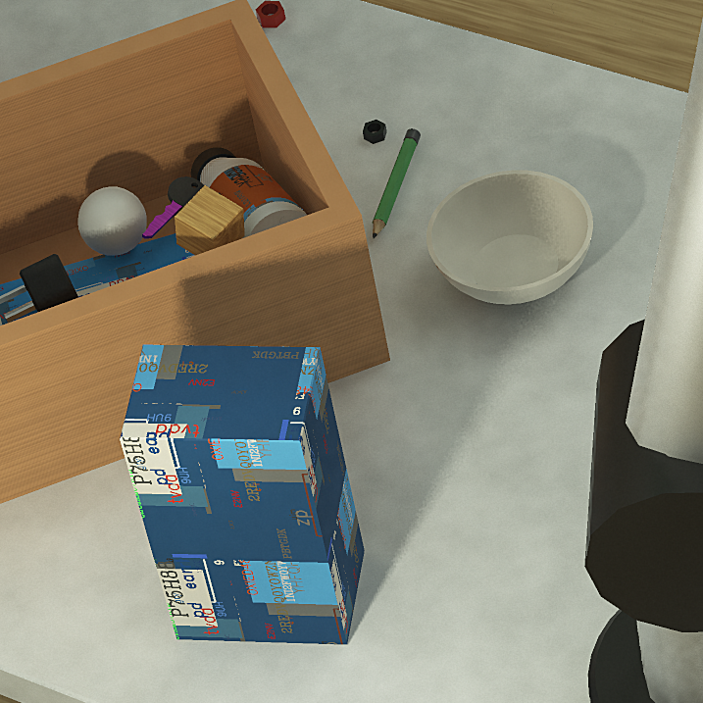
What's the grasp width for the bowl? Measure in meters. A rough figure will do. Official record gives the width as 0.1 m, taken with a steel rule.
0.1 m wide.
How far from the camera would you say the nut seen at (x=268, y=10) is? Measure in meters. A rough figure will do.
The camera is 2.5 m from the nut seen at (x=268, y=10).
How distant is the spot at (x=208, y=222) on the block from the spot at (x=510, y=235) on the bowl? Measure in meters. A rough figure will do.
0.2 m
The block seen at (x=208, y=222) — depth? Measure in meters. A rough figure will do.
Depth: 2.2 m.
